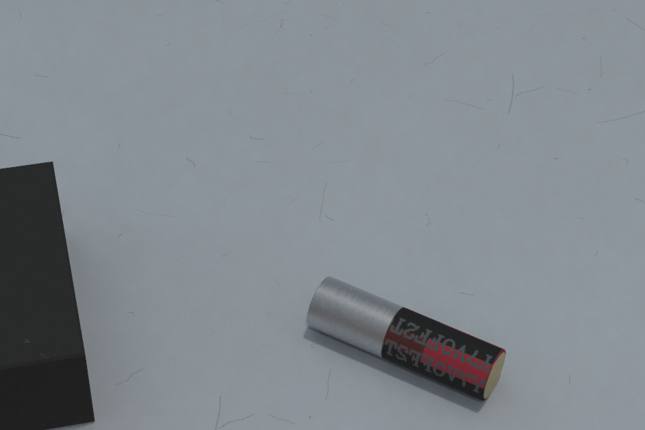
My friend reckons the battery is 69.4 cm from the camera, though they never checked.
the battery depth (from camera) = 56.4 cm.
